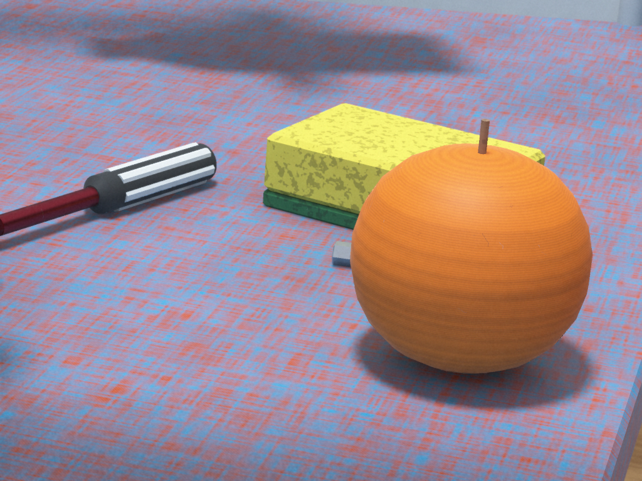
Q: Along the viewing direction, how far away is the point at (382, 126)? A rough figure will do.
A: Depth: 76 cm.
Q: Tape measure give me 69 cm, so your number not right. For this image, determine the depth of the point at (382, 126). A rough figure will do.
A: That's given as 69 cm.
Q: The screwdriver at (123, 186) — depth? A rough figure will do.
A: 66 cm.
